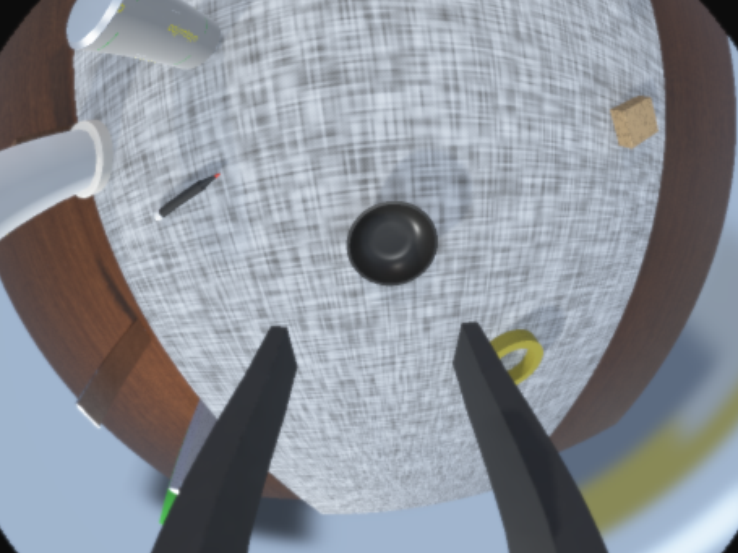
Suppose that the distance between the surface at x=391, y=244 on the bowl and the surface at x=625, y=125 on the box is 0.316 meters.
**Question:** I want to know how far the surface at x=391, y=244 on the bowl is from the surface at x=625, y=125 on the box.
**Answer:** 0.316 meters, going by the figure you gave.

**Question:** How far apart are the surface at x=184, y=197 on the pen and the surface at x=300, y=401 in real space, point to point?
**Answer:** It comes to 0.326 meters.

